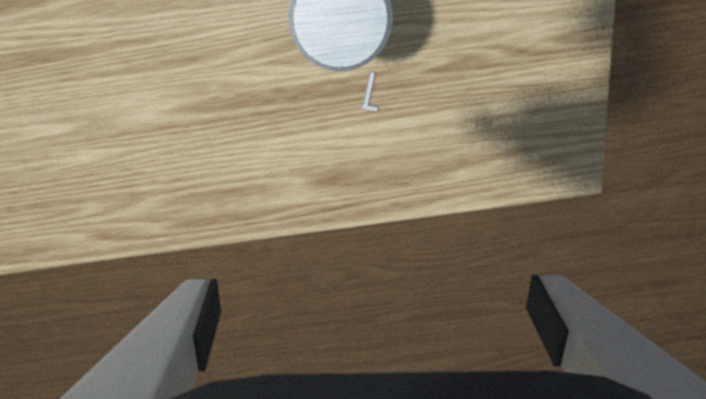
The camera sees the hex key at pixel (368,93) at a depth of 50.6cm.
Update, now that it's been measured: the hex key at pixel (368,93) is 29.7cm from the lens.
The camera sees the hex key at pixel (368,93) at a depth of 29.7cm.
